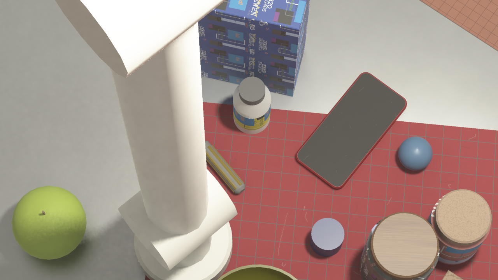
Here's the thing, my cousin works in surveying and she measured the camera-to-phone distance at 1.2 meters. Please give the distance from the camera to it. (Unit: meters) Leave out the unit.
1.2

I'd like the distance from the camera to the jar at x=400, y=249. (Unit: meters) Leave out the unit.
1.08

